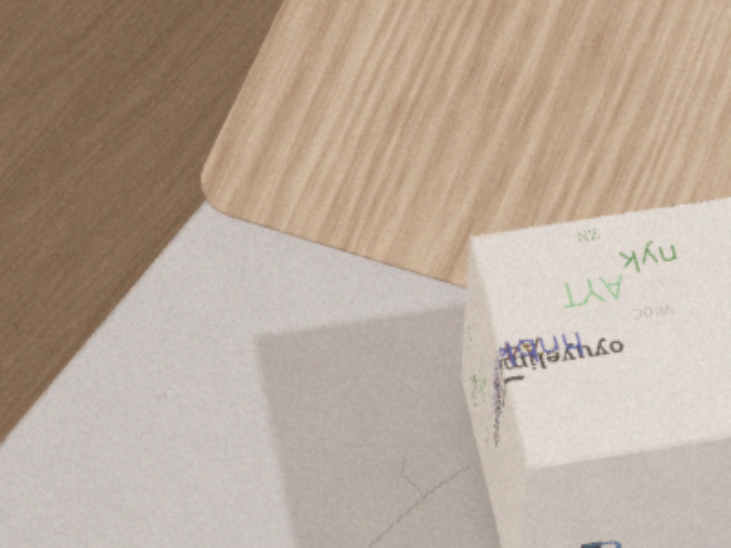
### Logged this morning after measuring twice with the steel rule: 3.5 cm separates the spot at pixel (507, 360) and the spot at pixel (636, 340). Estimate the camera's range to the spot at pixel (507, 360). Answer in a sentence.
The spot at pixel (507, 360) is at a depth of 86.6 cm.

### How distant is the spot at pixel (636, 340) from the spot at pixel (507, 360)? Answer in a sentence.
The vector from the spot at pixel (507, 360) to the spot at pixel (636, 340) has a length of 3.5 cm.

